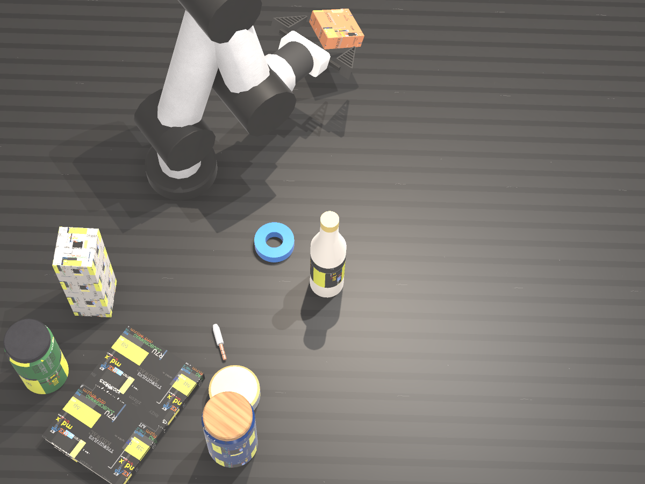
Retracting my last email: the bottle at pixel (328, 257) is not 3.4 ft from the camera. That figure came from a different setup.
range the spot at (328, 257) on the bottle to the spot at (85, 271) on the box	1.3 ft
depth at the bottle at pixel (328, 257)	5.9 ft
